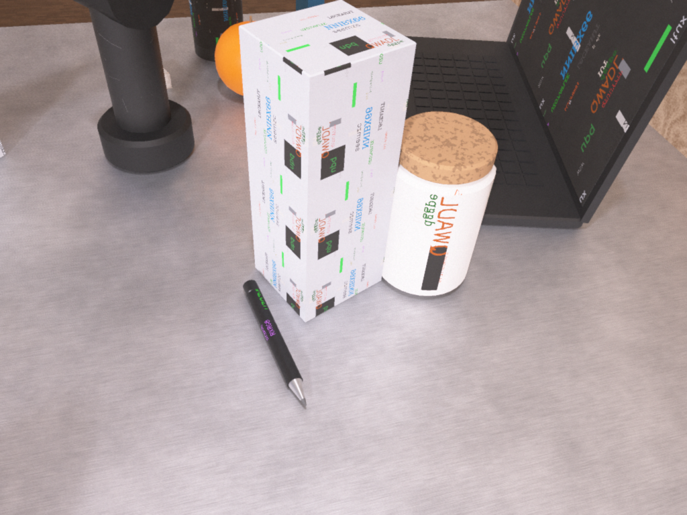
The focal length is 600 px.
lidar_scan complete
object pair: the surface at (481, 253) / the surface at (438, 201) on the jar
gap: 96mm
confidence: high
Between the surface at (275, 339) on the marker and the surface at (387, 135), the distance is 119mm.
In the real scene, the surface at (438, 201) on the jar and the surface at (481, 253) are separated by 96mm, point to point.
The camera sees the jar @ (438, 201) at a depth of 295mm.
